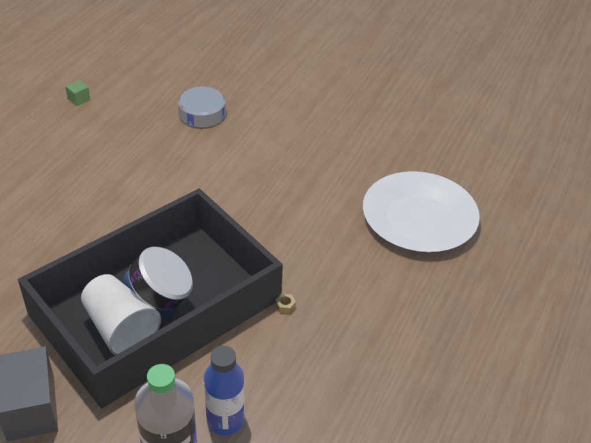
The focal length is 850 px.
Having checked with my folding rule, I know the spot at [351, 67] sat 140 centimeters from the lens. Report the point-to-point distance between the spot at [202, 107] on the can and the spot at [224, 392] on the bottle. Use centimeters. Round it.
Straight line: 54 centimeters.

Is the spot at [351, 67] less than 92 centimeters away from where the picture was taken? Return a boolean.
false

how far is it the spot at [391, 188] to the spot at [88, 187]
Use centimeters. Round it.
I get 42 centimeters.

